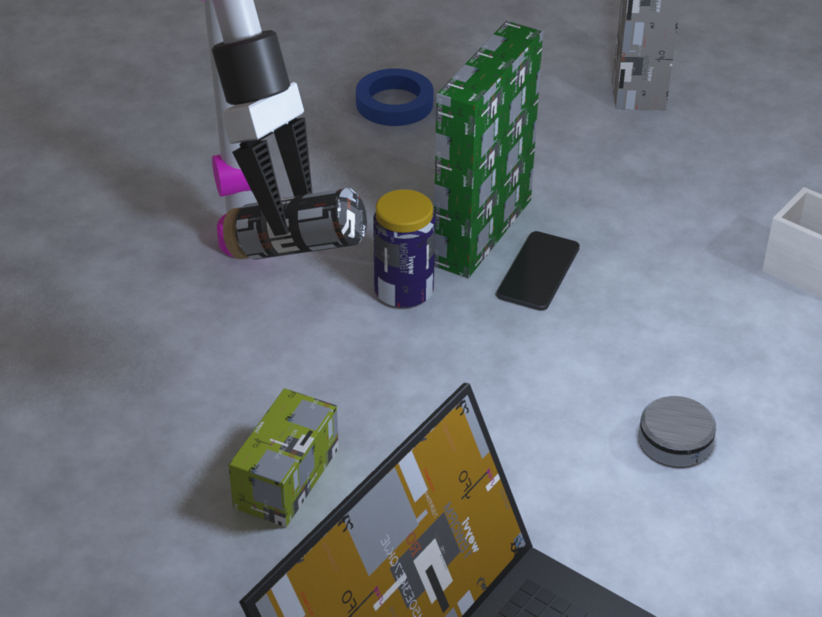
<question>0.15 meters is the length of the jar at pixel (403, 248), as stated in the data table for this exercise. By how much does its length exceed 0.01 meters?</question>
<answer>0.14 meters.</answer>
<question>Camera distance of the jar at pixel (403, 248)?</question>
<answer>1.91 meters.</answer>
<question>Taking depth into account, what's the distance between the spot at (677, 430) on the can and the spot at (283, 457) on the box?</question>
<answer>0.45 meters.</answer>
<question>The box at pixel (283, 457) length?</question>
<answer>0.15 meters.</answer>
